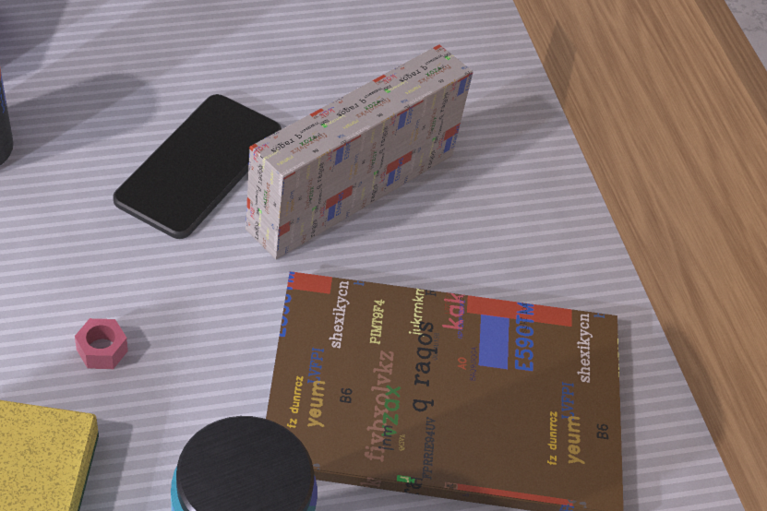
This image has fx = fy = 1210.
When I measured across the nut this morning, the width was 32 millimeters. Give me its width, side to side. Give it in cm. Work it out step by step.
True size = 3.2 cm (given)
Answer: 3.2 cm
